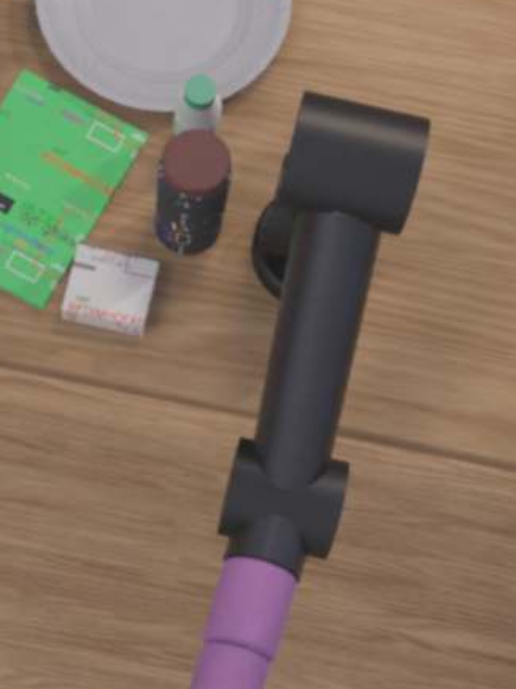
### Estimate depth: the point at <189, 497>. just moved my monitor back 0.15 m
2.04 m

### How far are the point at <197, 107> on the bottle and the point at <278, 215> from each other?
0.14 m

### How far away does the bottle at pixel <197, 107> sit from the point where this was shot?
1.35 m

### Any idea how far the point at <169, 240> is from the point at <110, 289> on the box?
0.08 m

